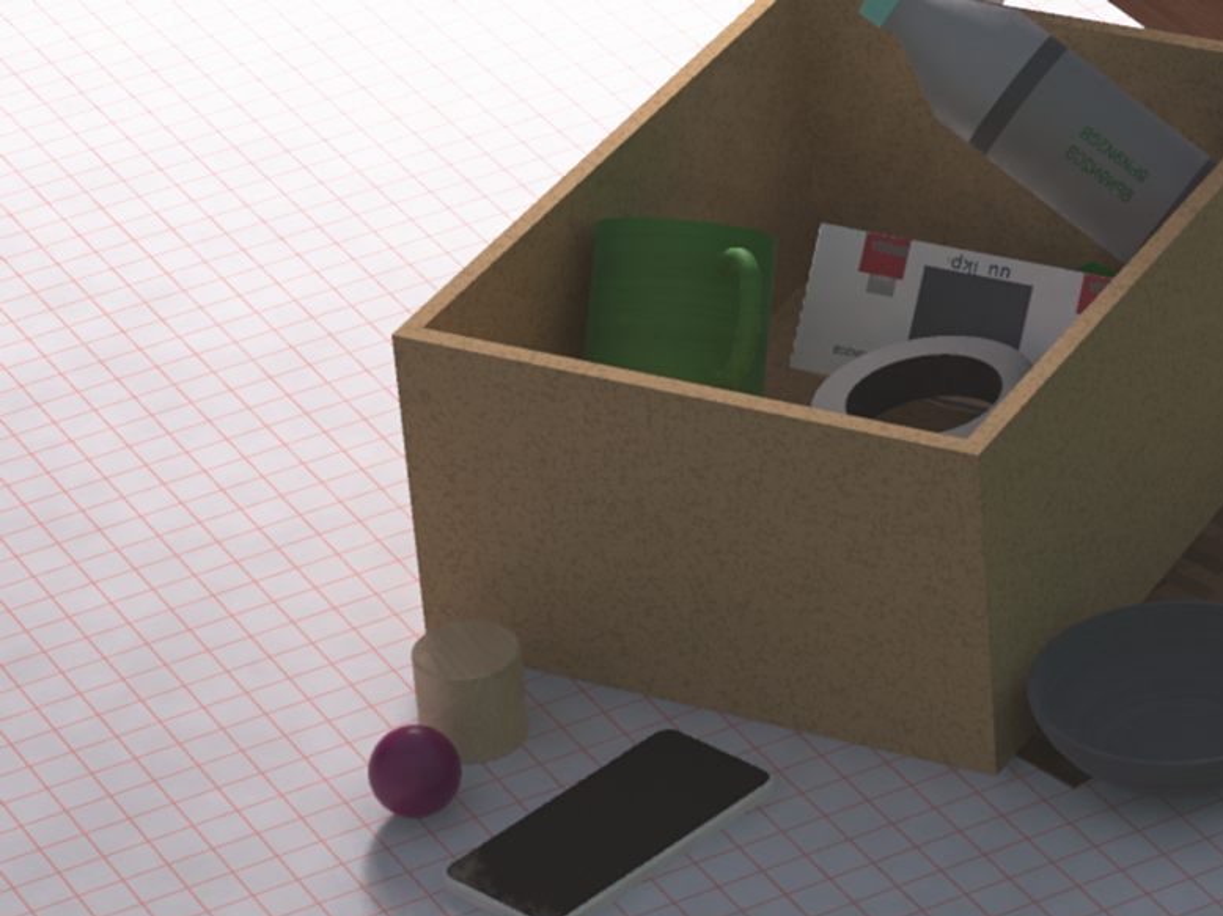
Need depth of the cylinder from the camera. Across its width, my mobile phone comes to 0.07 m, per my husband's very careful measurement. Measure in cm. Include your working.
Real size ~ 4.9 cm
Opposite edges: (417, 697), (523, 686)
Apparent size = sqrt((523 - 417)**2 + (697 - 686)**2) = 107 px
Focal length ~ 6130 px
Distance from the camera = focal length * real size / apparent size = 6130 * 4.9 / 107 = 280.7 cm
